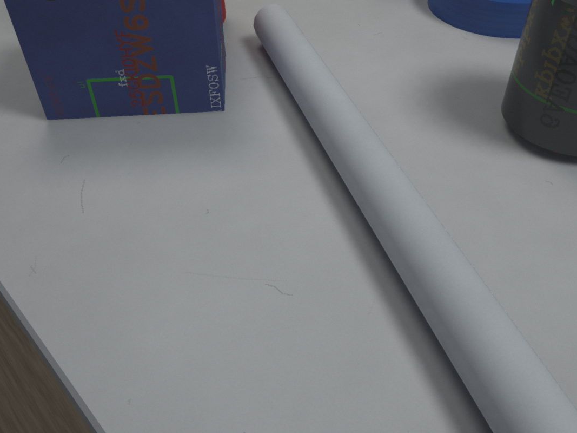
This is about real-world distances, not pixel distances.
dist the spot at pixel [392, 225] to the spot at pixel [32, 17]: 20 centimeters.
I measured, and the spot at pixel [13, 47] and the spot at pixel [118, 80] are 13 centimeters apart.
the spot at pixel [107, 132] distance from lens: 31 centimeters.
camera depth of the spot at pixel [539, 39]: 27 centimeters.
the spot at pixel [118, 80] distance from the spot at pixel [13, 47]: 13 centimeters.
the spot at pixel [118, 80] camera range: 31 centimeters.
